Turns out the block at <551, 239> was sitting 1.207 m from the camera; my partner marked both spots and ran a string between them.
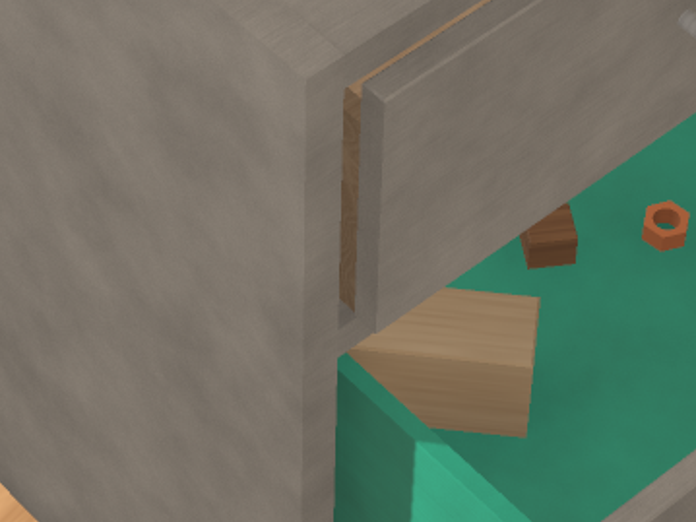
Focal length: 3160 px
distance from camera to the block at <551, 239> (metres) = 1.207
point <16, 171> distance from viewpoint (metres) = 1.137
